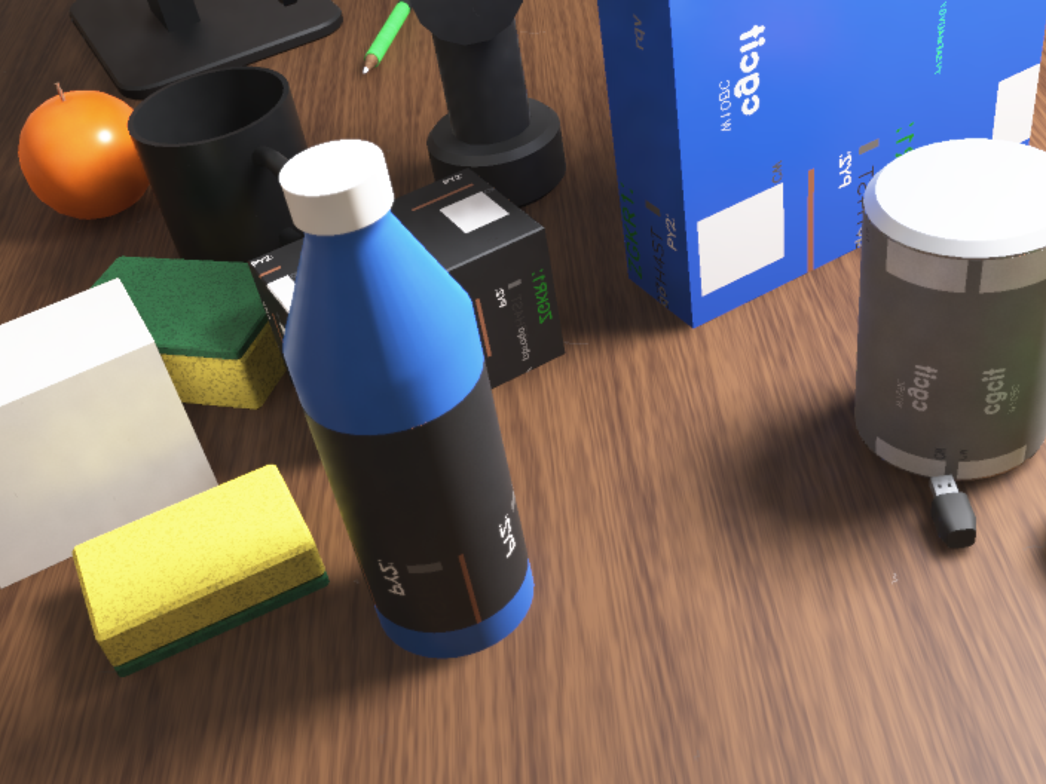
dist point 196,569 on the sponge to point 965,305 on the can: 29 cm.
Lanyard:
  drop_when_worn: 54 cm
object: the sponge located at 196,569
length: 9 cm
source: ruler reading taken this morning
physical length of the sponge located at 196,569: 9 cm.
